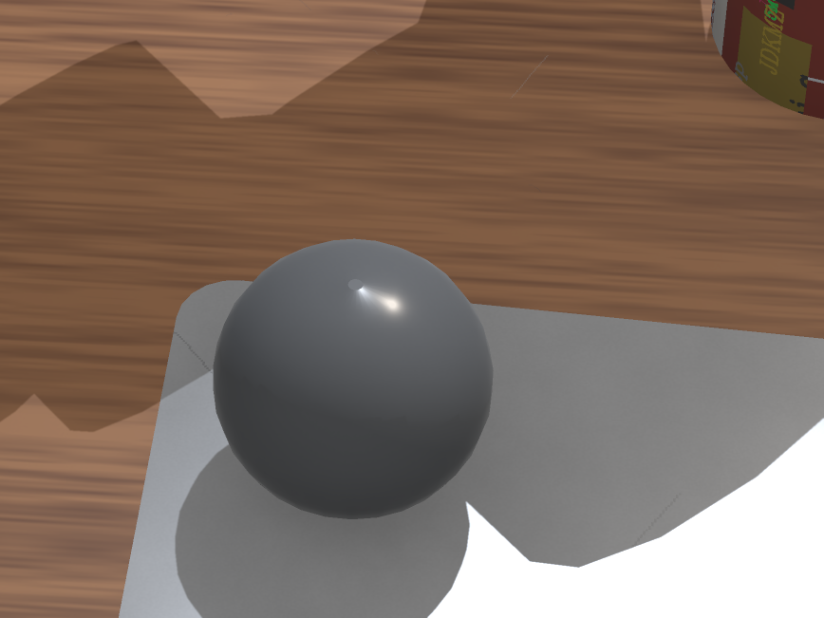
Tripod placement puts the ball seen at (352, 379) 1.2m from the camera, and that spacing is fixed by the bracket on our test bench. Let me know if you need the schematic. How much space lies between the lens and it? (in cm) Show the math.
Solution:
Depth: about 120.0 cm (given)
There's nothing to calculate: the depth is 120.0 cm.
